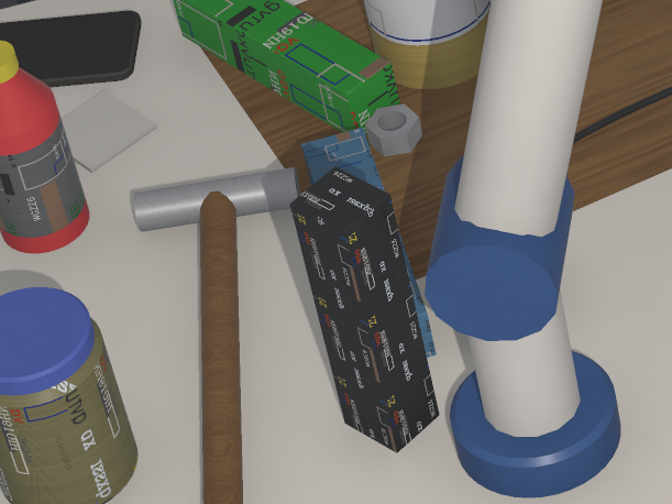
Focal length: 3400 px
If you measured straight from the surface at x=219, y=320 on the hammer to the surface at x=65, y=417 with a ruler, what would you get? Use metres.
0.17 metres.

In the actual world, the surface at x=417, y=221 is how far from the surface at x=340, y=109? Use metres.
0.11 metres.

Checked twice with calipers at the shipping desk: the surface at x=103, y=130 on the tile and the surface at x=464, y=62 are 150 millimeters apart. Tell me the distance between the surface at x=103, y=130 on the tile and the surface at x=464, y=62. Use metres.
0.15 metres.

